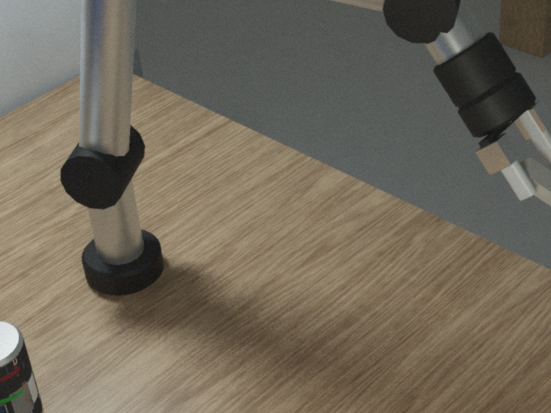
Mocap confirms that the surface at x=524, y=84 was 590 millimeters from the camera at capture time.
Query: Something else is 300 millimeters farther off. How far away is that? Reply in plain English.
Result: It works out to 890 millimeters.
